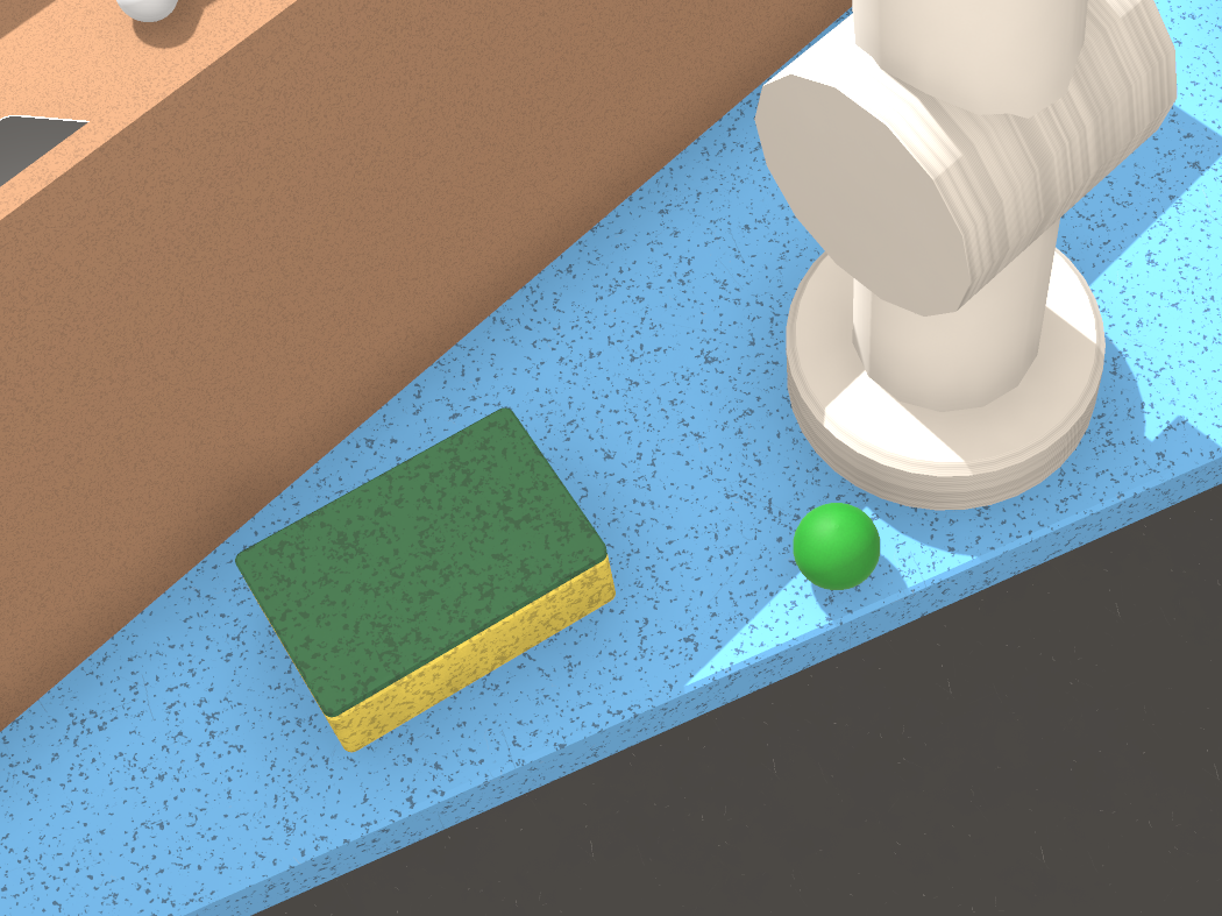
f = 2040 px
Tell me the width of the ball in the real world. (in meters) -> 0.032 m.
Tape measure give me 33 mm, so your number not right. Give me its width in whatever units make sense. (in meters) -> 0.033 m.
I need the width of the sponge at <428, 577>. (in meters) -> 0.117 m.
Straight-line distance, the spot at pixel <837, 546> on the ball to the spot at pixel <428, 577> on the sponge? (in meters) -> 0.152 m.
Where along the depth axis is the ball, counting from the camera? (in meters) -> 0.765 m.
